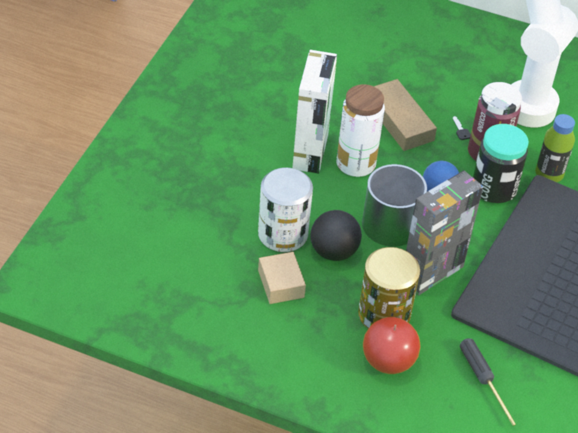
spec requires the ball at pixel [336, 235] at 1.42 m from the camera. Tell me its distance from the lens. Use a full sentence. The depth of the ball at pixel [336, 235] is 1.89 m.
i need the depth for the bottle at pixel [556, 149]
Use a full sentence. The depth of the bottle at pixel [556, 149] is 2.02 m.
